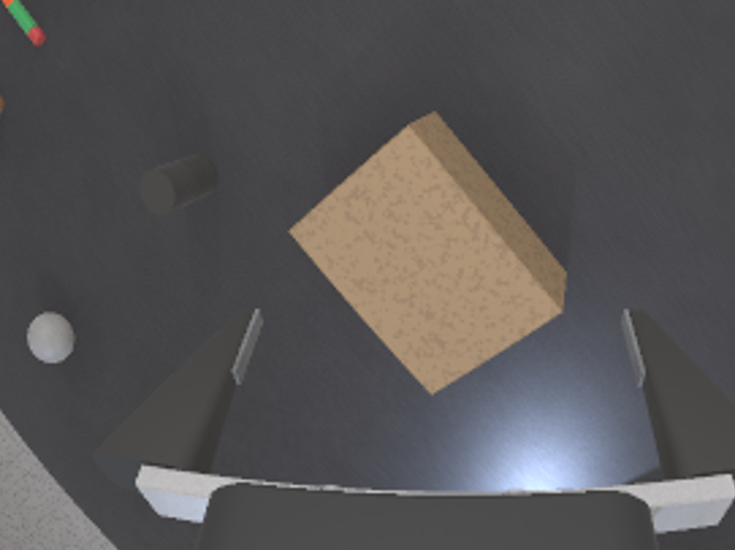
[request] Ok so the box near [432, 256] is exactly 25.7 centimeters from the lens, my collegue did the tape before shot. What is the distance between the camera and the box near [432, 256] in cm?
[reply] 25.7 centimeters
